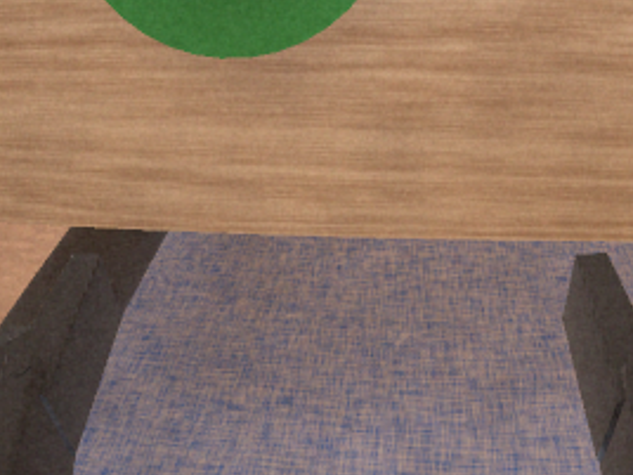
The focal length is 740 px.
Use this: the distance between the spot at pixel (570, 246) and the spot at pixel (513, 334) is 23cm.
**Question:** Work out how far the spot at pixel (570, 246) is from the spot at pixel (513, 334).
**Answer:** The spot at pixel (570, 246) and the spot at pixel (513, 334) are 23cm apart.

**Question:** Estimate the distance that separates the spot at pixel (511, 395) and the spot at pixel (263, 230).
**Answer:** Straight-line distance, the spot at pixel (511, 395) to the spot at pixel (263, 230): 41.7cm.

